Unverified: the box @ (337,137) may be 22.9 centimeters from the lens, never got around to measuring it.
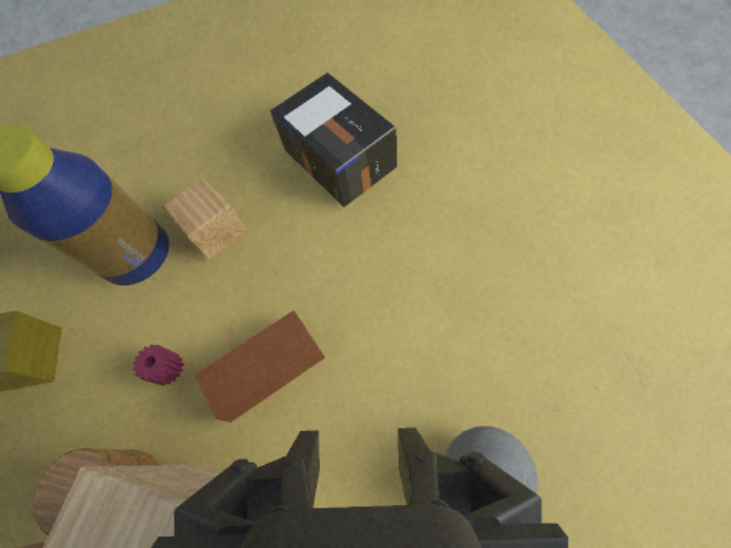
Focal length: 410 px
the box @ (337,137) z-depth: 26 centimeters
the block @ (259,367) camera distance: 22.4 centimeters
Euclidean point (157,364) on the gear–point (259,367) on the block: 5.9 centimeters
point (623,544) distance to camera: 19.6 centimeters
